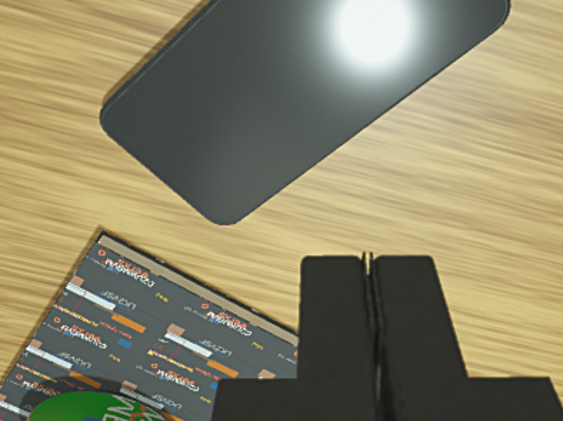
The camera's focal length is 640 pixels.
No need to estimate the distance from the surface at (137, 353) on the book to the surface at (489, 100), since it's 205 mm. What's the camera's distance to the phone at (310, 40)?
Roughly 222 mm.
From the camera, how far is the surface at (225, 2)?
Roughly 218 mm.
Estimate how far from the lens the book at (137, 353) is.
Roughly 322 mm.
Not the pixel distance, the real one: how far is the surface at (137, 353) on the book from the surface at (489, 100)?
205 mm.
